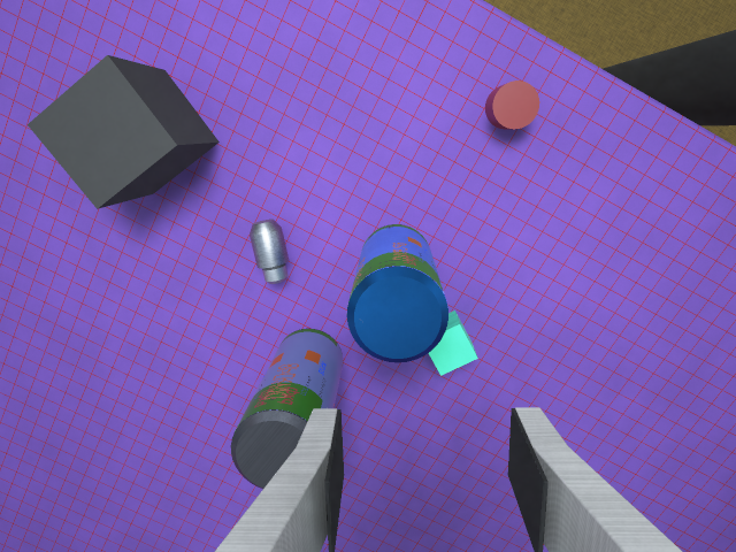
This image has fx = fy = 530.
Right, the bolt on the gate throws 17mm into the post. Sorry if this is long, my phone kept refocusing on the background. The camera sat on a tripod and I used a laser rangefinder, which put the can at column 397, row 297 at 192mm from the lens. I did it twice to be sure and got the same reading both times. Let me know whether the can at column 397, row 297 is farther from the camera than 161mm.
Yes

